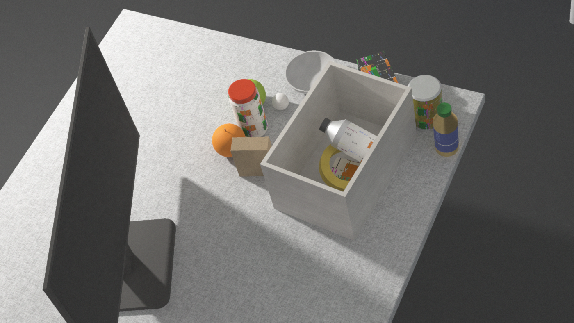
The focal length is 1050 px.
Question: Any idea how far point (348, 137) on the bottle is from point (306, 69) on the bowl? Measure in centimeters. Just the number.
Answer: 37

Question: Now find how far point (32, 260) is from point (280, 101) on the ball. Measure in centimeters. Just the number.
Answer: 66

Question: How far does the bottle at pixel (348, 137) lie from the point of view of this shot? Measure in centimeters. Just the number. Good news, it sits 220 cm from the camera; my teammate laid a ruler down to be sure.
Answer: 220

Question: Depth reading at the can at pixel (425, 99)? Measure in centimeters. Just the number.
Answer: 227

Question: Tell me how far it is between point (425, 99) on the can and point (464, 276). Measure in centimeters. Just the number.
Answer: 78

